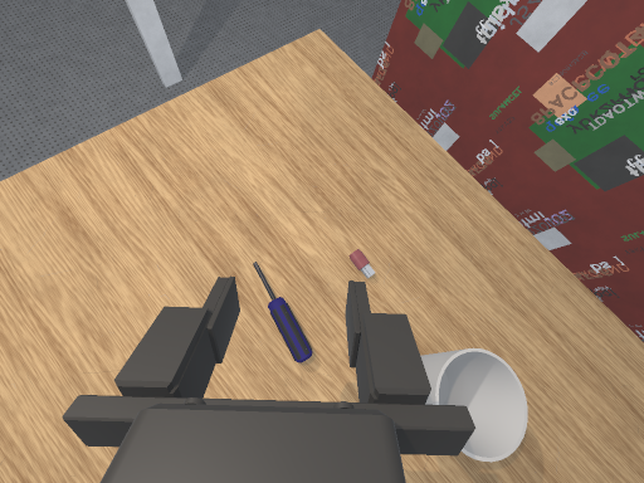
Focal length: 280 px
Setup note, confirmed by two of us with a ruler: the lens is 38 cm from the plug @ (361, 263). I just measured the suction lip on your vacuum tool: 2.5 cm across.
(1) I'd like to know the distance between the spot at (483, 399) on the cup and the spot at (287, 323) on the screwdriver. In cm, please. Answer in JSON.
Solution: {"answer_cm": 23.4}
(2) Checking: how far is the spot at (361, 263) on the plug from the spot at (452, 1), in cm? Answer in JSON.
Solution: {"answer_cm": 61.1}
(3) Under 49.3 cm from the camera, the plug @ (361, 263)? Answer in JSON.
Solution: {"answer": true}
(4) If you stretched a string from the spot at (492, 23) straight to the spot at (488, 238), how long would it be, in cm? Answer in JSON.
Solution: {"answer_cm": 45.1}
